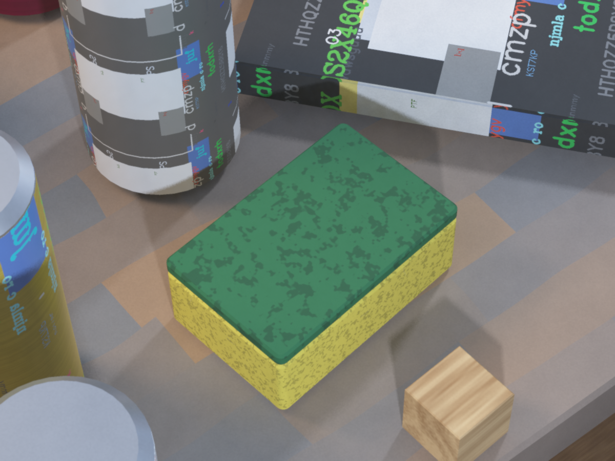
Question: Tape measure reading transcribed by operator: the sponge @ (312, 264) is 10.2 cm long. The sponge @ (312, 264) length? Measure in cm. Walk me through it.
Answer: True size: about 10.2 cm, as given
No estimate is needed, so the answer is 10.2 cm.
